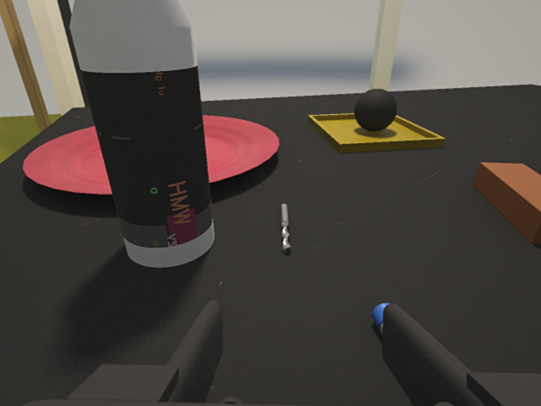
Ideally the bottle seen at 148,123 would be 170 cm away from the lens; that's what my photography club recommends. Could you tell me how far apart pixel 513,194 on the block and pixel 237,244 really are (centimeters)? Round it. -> 21 cm
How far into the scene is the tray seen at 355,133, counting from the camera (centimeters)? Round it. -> 46 cm
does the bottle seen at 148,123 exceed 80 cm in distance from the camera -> no
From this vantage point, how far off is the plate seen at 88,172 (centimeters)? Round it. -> 33 cm
